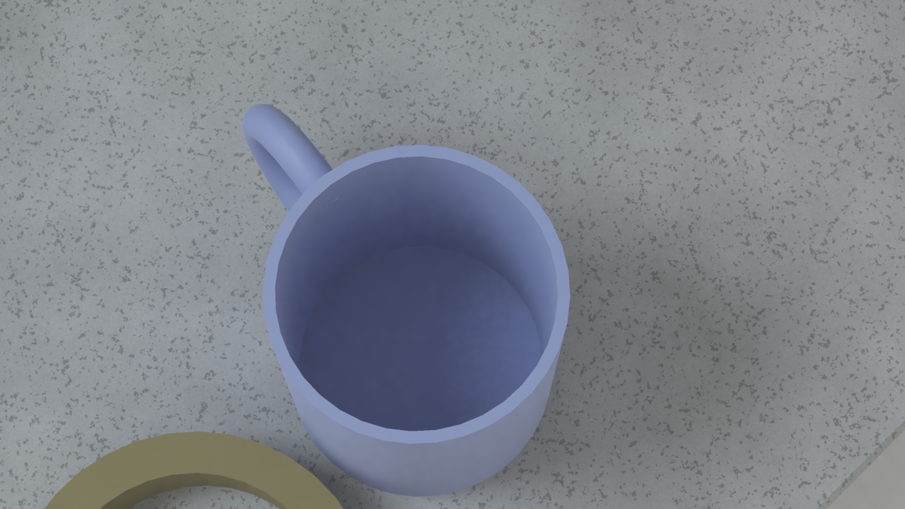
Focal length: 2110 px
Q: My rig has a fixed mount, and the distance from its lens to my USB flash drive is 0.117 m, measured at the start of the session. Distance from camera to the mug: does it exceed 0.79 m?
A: nope
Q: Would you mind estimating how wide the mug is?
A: approx. 0.075 m
